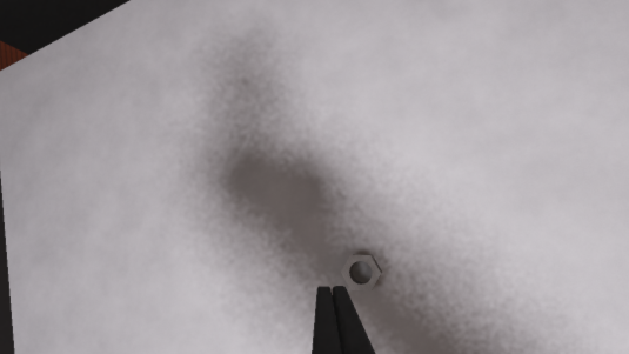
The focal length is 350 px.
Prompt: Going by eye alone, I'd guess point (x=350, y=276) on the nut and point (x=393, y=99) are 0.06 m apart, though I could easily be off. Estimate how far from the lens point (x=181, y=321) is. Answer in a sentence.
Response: In camera coordinates, point (x=181, y=321) has a depth of 0.37 m.

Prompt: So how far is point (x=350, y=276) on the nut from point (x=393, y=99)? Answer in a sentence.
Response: A straight line from point (x=350, y=276) on the nut to point (x=393, y=99) would be 0.181 m long.

